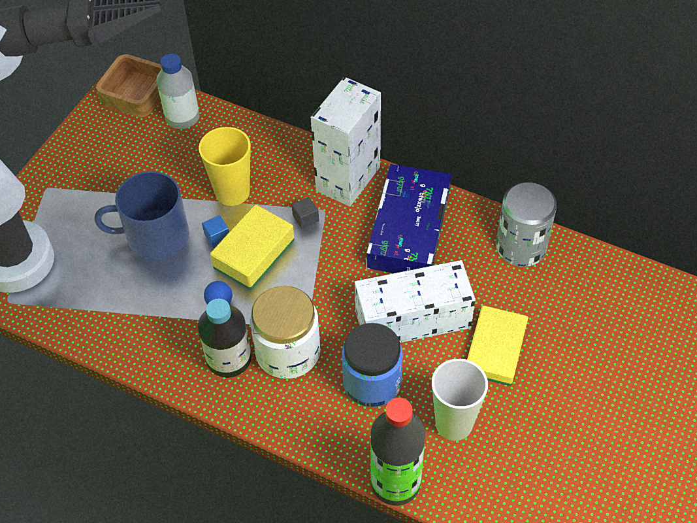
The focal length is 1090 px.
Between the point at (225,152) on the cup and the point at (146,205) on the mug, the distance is 0.14 m.
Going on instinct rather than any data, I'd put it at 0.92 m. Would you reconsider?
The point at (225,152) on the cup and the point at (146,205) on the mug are 0.14 m apart.
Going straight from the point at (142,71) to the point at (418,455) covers 0.86 m.
